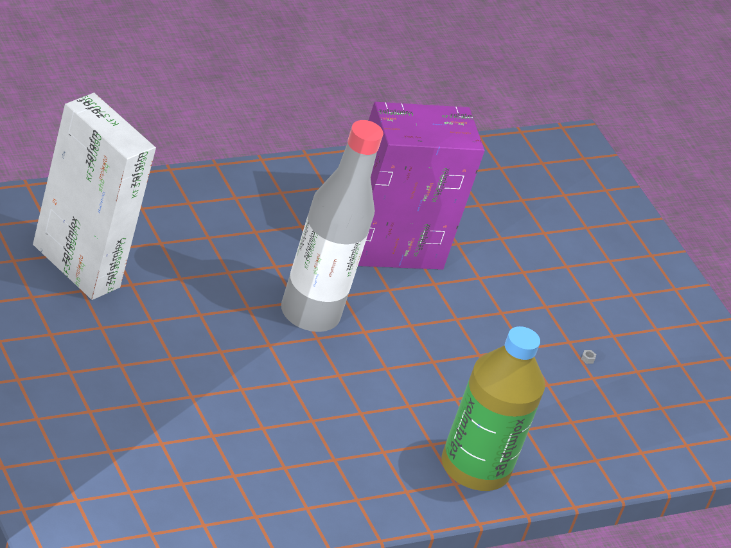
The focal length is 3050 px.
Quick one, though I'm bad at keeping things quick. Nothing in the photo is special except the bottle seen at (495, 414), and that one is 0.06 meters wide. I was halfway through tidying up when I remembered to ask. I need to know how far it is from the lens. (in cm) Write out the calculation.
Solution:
Actual span ≈ 6.0 cm (given)
Edges: (463, 394), (531, 420)
Apparent span = sqrt((531 - 463)^2 + (420 - 394)^2) = 73 px
Distance from the camera = focal length * actual span / apparent span = 3050 * 6.0 / 73 = 250.7 cm
